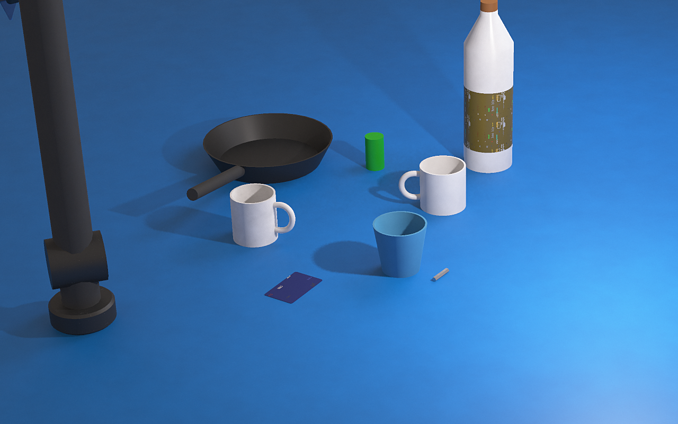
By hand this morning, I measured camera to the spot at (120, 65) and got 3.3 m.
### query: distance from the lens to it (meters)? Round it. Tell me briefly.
Depth: 3.3 m.

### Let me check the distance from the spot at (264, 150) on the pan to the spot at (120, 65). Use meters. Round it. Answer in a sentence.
It comes to 0.6 m.

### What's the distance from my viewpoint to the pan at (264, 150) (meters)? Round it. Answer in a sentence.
That's 2.9 m.

